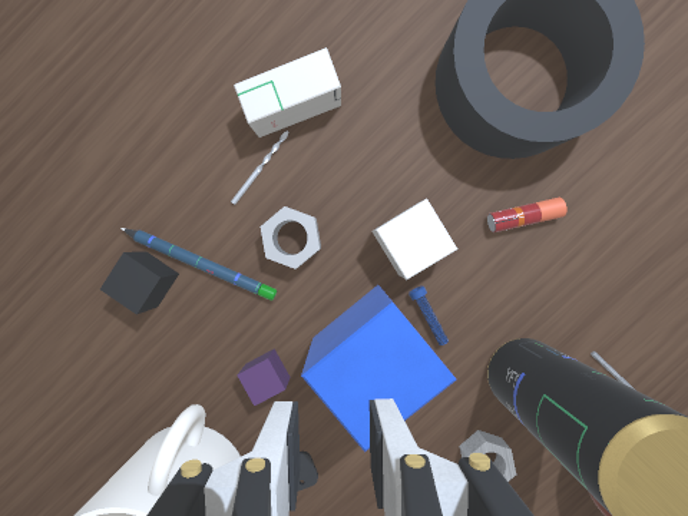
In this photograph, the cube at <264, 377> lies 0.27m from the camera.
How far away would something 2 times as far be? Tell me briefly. It works out to 0.54m.
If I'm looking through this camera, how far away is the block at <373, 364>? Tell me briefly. The distance from the camera to the block at <373, 364> is 0.208m.
